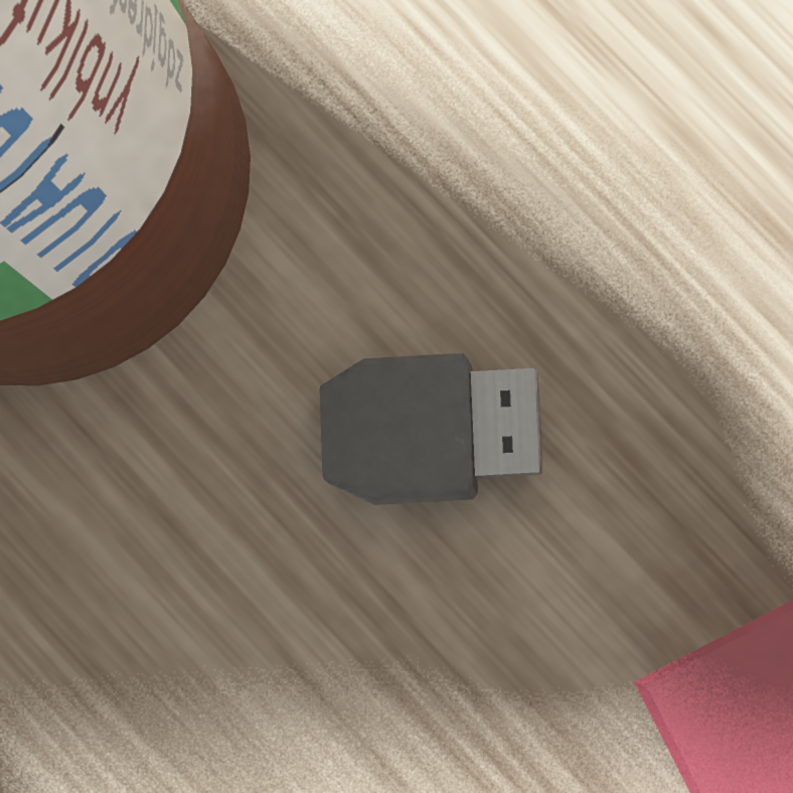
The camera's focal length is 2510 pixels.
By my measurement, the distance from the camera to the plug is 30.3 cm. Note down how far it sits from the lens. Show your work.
Distance ≈ 30.3 cm (from the question)
No estimate is needed, so the answer is 30.3 cm.
